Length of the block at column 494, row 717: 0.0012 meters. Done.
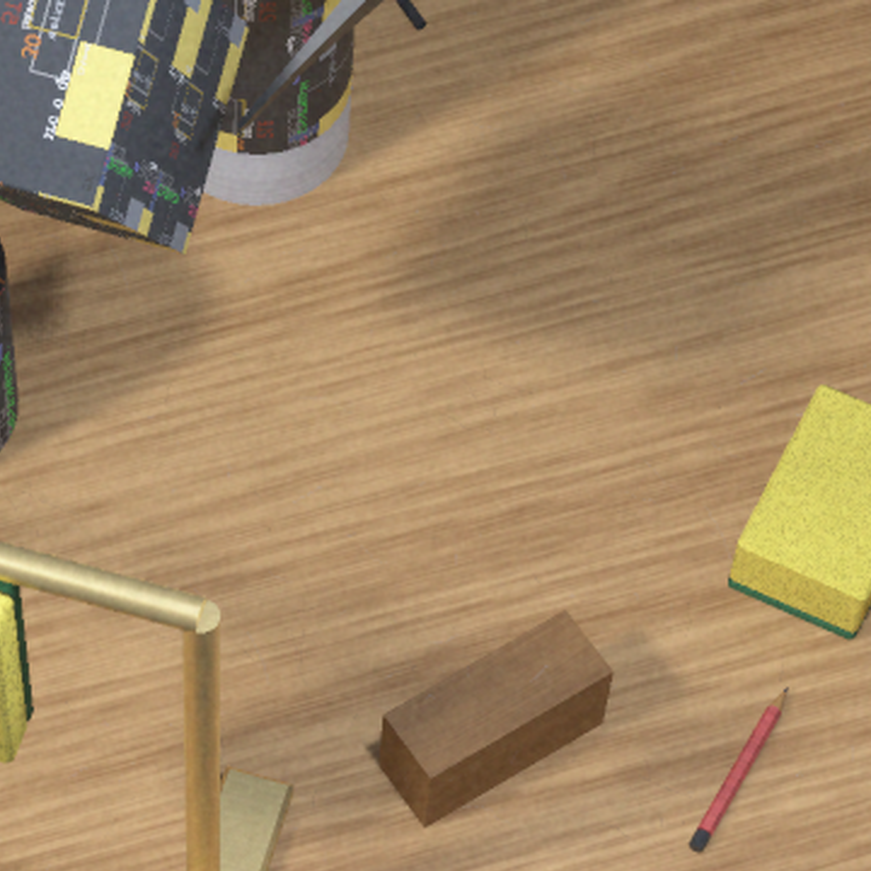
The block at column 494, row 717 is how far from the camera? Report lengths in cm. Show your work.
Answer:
0.0012 meters can't be right, so I'll go by the picture.
True size ≈ 10.2 cm
Opposite edges: (390, 779), (598, 656)
Apparent size = √((598 - 390)² + (779 - 656)²) = 242 px
Focal length ≈ 3610 px
Distance = focal length × true size / apparent size = 3610 × 10.2 / 242 = 152.2 cm
